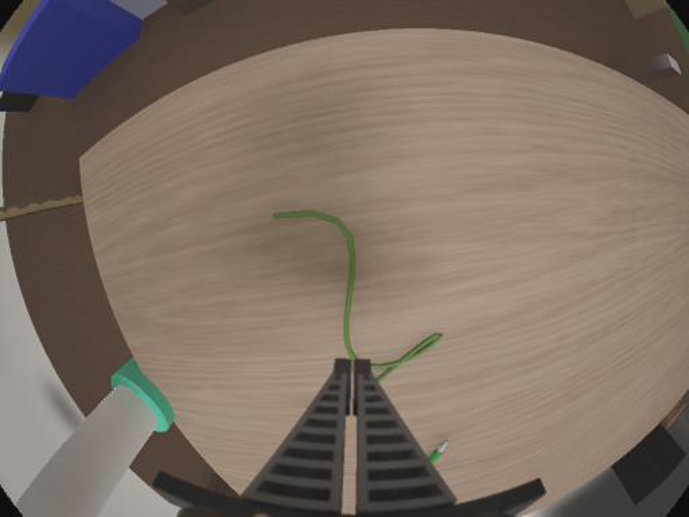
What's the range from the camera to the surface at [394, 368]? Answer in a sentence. The surface at [394, 368] is at a depth of 0.17 metres.
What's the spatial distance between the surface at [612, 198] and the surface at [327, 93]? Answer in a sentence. The 3D distance between the surface at [612, 198] and the surface at [327, 93] comes to 0.24 metres.
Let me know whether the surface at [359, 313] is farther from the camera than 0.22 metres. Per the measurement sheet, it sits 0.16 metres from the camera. No.
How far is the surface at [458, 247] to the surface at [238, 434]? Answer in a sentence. The direct distance between the surface at [458, 247] and the surface at [238, 434] works out to 0.27 metres.
